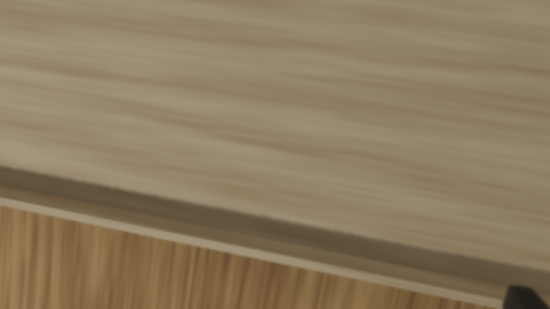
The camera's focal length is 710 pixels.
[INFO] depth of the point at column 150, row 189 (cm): 25.2
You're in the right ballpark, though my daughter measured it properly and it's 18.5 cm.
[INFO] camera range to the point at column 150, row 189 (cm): 18.5
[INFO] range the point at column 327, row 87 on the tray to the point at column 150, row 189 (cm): 5.3
